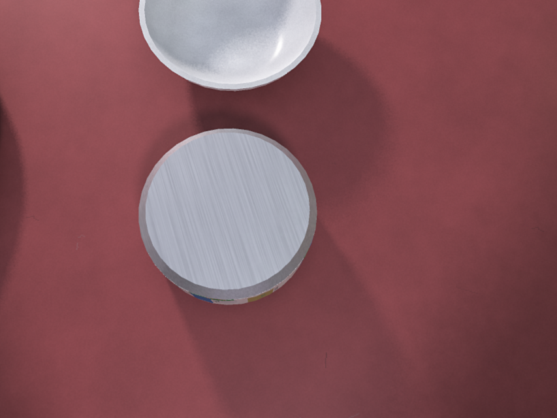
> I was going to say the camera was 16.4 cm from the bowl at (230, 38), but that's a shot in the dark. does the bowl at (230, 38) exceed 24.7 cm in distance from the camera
yes
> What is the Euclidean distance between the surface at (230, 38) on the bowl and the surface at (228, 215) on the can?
around 12.1 cm
